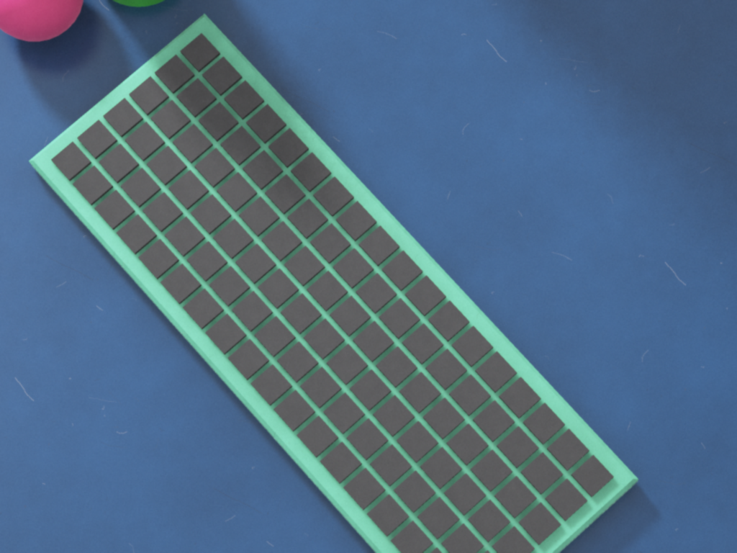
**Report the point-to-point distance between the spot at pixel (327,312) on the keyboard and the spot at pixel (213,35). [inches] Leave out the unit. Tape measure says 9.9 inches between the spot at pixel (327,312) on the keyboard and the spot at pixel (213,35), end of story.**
9.9

